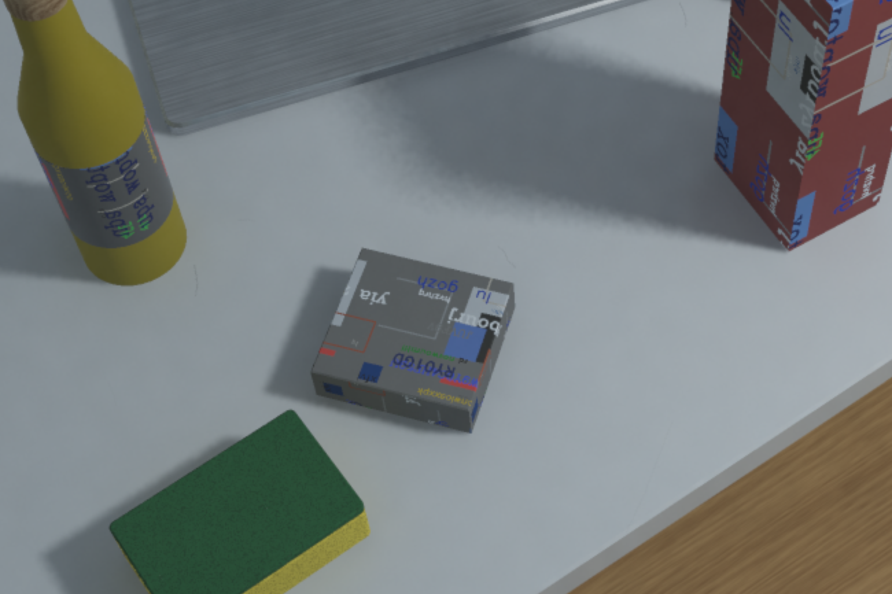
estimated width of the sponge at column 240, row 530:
7.6 centimetres
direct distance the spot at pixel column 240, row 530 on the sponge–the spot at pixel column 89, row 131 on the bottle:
21.3 centimetres
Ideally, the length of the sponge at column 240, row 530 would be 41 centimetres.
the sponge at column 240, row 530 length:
10.8 centimetres
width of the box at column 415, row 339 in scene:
9.3 centimetres
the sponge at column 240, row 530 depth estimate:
84.2 centimetres
